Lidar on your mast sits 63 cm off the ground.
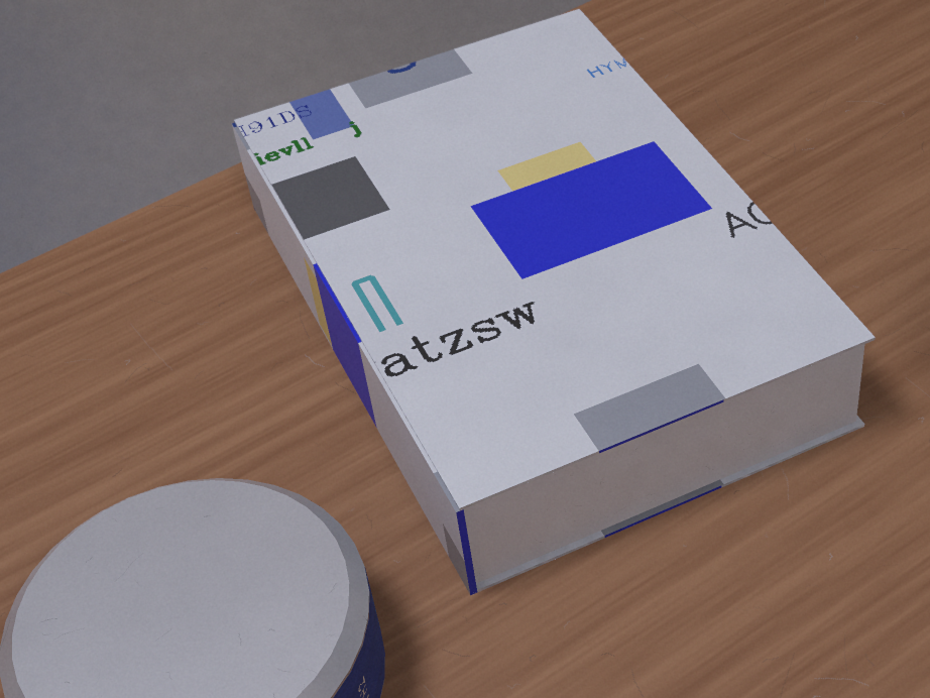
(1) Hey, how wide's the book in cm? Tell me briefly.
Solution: The book measures 12.4 cm across.
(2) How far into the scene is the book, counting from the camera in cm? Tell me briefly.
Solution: The range from the camera to the book is 43.6 cm.
